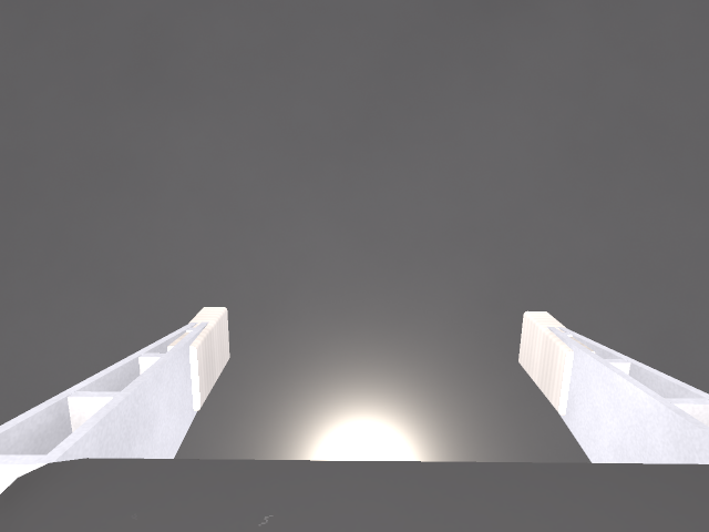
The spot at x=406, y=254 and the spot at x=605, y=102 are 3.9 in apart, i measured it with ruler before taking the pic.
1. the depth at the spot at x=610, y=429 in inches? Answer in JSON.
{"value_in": 3.9}
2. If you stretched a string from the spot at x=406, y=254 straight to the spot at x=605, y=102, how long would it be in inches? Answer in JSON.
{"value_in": 3.9}
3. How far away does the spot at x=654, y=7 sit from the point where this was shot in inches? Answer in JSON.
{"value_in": 7.5}
